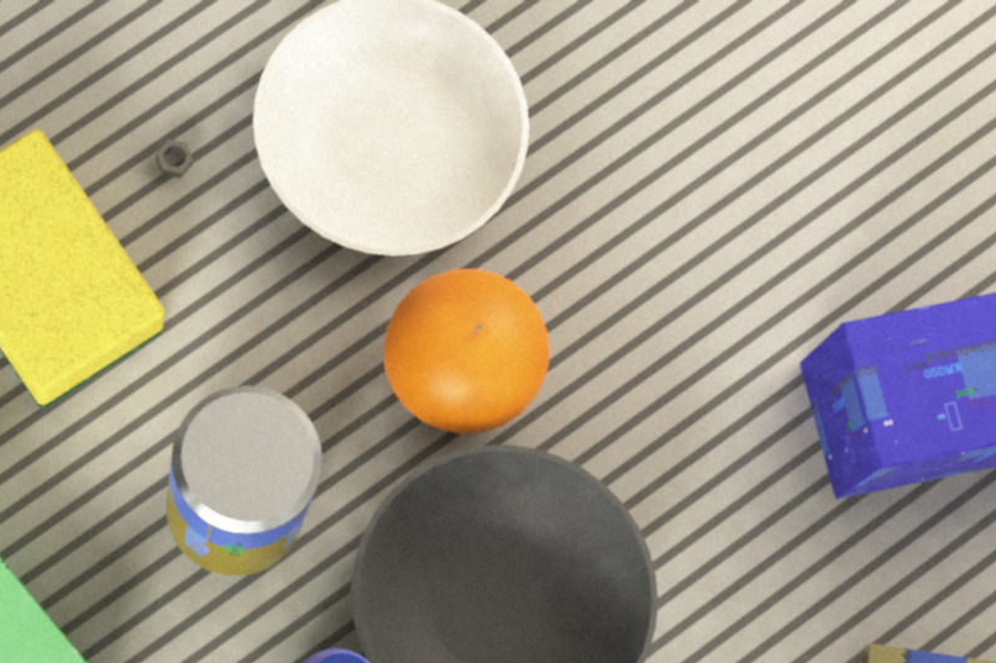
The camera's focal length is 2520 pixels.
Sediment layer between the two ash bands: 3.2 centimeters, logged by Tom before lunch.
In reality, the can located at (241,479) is 6 centimeters wide.
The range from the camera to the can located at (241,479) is 110 centimeters.
